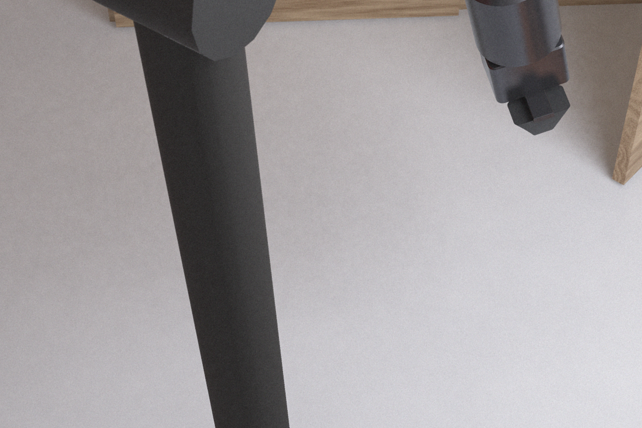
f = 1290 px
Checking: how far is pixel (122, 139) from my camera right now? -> ~137.6 centimetres
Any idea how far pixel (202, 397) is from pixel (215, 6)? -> ~66.9 centimetres
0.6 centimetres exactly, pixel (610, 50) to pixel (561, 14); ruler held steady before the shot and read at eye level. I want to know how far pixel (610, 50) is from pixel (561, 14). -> Roughly 8.2 centimetres. The 0.6 centimetres figure must have the wrong number or unit.
